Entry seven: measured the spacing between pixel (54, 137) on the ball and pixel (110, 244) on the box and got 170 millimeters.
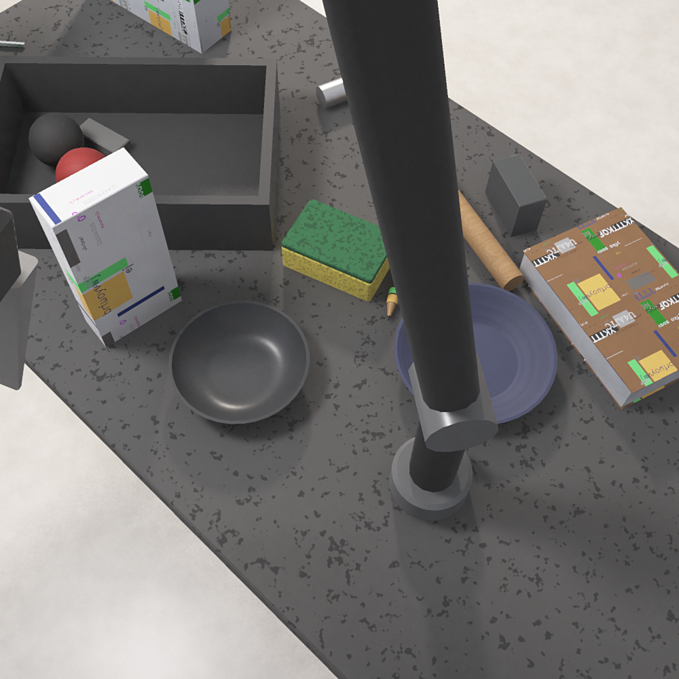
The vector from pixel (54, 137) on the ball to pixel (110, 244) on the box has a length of 170 millimeters.
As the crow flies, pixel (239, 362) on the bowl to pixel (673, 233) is 888 millimeters.
